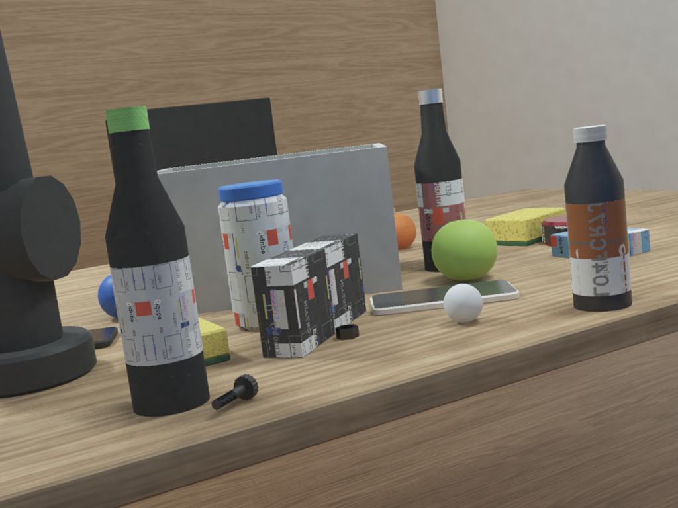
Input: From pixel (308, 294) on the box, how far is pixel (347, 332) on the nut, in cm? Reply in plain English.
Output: 5.7 cm
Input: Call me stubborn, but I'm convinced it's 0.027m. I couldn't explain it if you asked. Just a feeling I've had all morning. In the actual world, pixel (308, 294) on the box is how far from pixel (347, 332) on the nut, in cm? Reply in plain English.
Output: They're about 5.7 cm apart.
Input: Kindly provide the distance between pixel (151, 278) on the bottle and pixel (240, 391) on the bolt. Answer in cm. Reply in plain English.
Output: About 10.8 cm apart.
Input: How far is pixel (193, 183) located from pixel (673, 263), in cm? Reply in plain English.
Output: The distance is about 55.8 cm.
